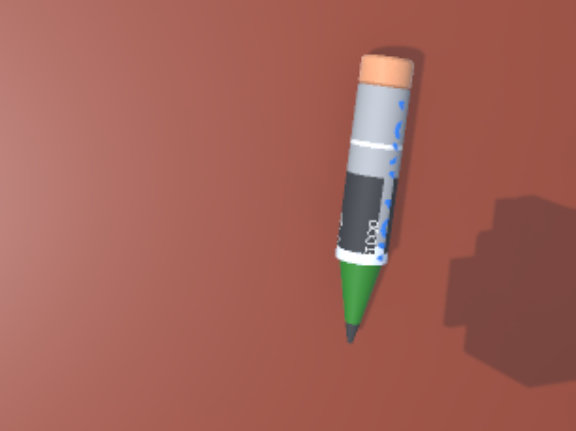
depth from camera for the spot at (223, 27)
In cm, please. It's about 24.2cm away.
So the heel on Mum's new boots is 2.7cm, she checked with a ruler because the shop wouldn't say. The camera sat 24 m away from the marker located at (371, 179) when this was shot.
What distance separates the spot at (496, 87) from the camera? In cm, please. 25.7cm from the camera.
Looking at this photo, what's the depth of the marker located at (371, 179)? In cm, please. 24 m can't be right. It looks like about 24cm.
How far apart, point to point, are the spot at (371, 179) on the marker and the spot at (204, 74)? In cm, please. It's about 6.5cm.
